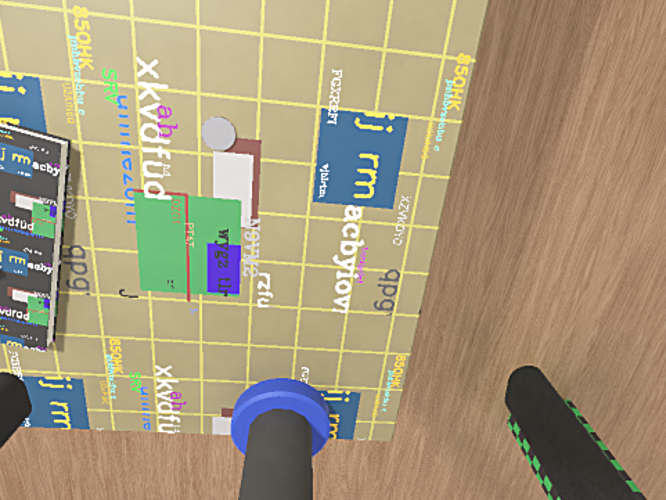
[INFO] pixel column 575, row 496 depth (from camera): 2.6 in
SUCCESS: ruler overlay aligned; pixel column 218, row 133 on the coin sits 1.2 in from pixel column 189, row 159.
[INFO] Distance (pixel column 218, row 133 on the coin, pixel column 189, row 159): 1.2 in
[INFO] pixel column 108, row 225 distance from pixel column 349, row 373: 9.6 in
